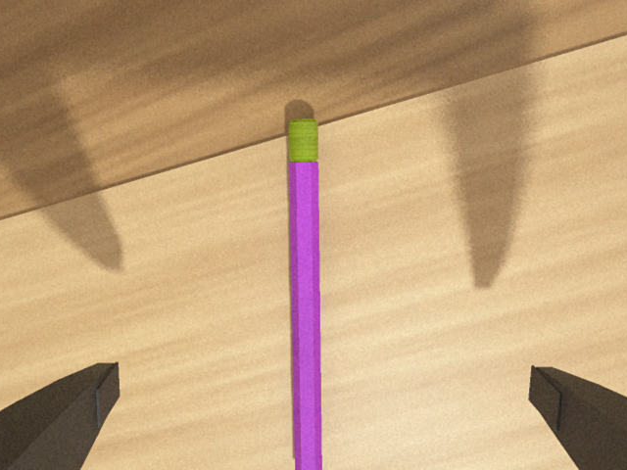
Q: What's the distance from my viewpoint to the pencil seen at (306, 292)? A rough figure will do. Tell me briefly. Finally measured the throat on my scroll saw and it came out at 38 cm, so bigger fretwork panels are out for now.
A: 18 cm from the camera.
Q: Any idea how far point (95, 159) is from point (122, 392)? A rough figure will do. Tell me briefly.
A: roughly 8 cm
